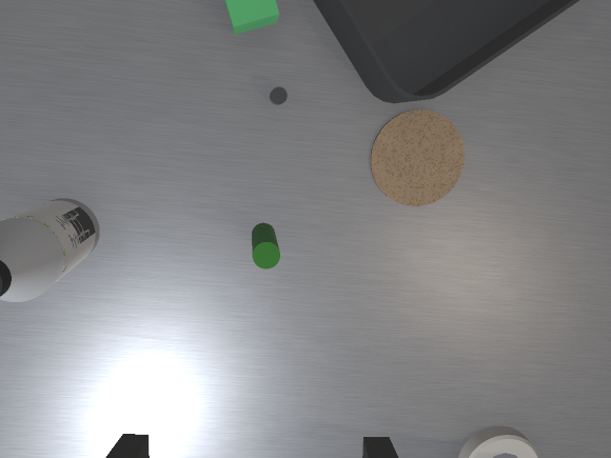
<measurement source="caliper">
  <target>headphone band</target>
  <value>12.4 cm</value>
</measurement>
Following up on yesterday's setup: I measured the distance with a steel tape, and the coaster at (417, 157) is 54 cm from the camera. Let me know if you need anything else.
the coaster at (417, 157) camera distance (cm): 54
